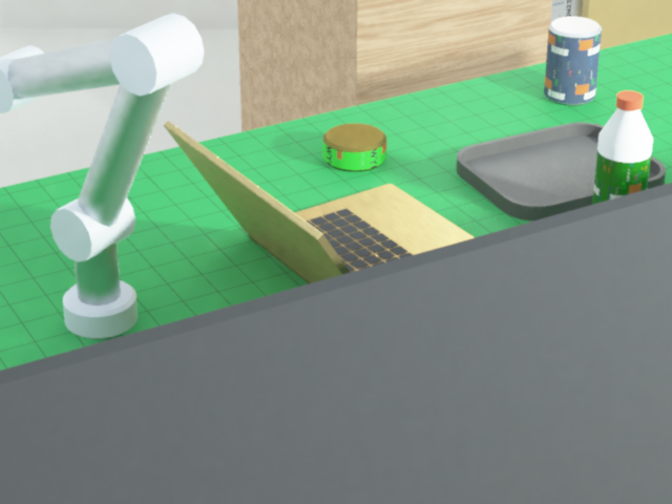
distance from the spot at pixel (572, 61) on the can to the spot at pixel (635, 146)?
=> 0.39 meters
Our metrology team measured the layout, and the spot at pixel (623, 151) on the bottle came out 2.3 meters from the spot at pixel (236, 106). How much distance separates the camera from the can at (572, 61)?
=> 2.16 meters
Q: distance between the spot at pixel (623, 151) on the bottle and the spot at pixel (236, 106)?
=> 2.3 meters
